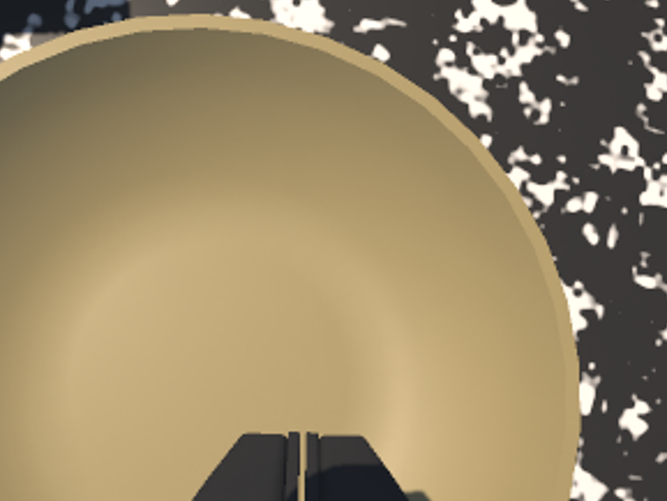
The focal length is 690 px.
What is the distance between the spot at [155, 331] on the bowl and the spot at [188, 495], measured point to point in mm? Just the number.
36
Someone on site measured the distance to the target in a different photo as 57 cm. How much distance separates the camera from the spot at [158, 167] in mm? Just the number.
153
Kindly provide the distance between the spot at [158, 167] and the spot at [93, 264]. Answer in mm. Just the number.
26
